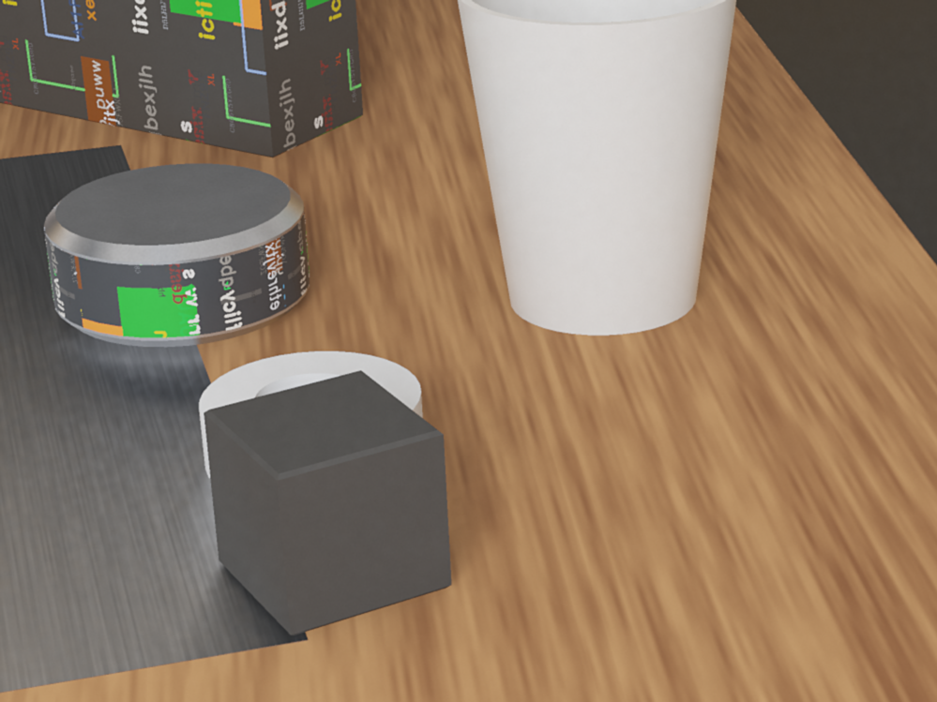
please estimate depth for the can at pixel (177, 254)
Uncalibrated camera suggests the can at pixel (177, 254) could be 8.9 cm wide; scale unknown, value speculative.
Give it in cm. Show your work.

True size ≈ 8.3 cm
Edges: (50, 268), (305, 242)
Size in the image = √((305 − 50)² + (268 − 242)²) = 256 px
Focal length ≈ 2320 px
Distance from the camera = focal length × true size / size in the image = 2320 × 8.3 / 256 = 75.2 cm
